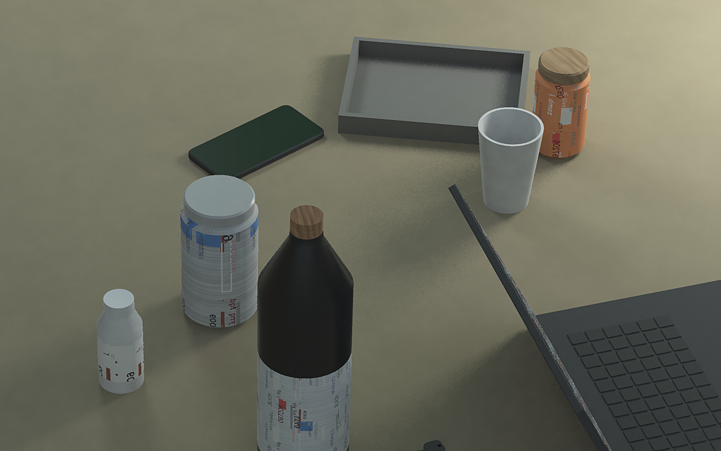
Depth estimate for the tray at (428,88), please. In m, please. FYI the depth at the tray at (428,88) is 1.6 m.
1.6 m.
